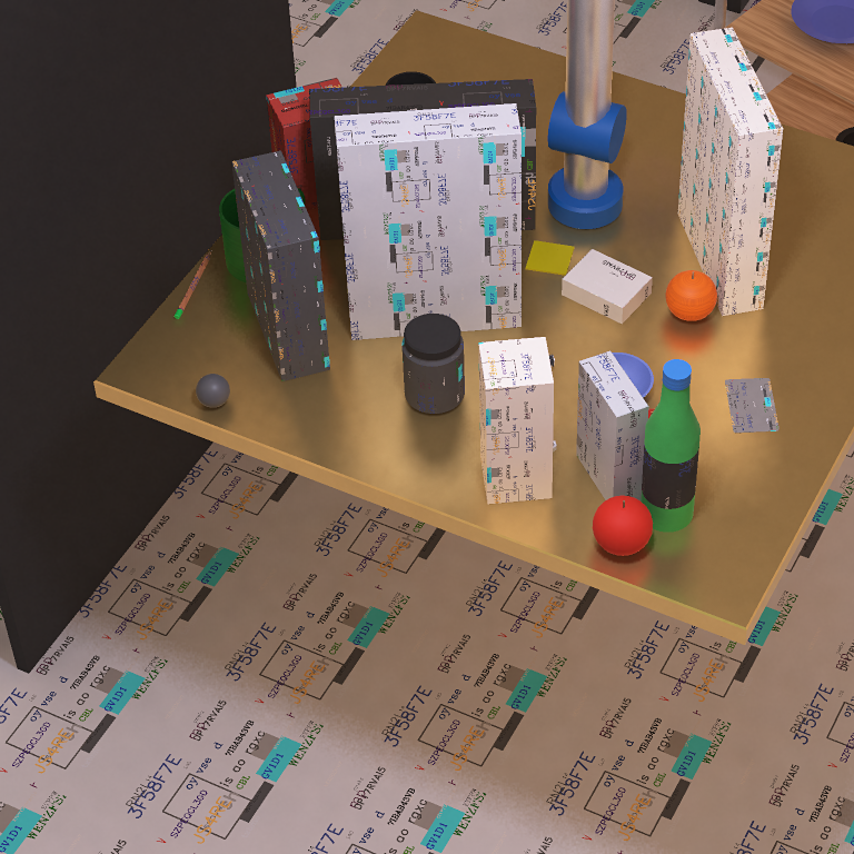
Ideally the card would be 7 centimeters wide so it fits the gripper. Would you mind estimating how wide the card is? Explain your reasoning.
Depth ≈ 266.5 cm
Edge pixels: (729, 409), (773, 401)
Apparent size = √((773 - 729)² + (409 - 401)²) = 45 px
Focal length ≈ 2260 px
True size = depth · apparent size / focal length = 266.5 · 45 / 2260 = 5.3 cm
